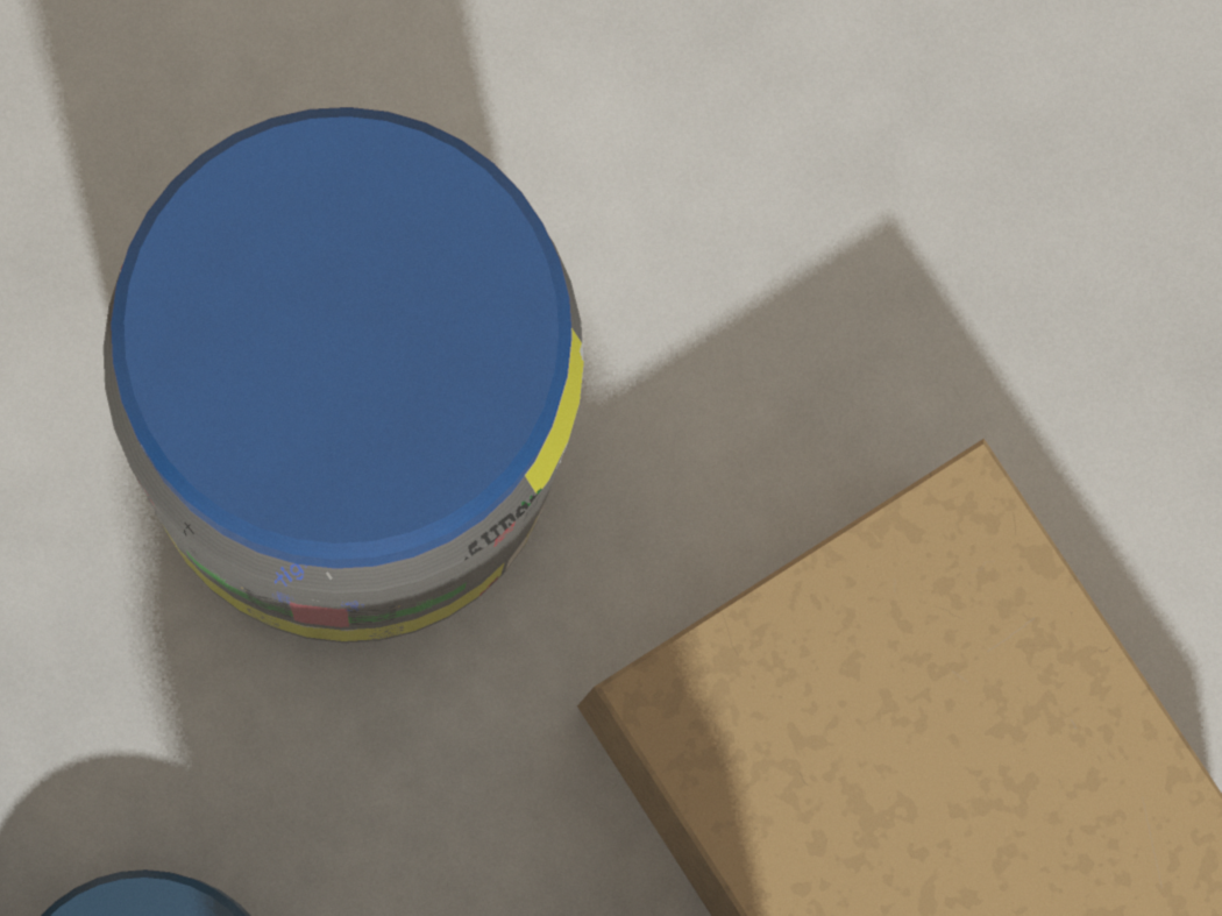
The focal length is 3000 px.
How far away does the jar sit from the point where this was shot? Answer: about 42.2 cm
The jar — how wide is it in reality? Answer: about 7 cm
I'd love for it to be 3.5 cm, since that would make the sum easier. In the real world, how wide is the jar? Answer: about 7 cm
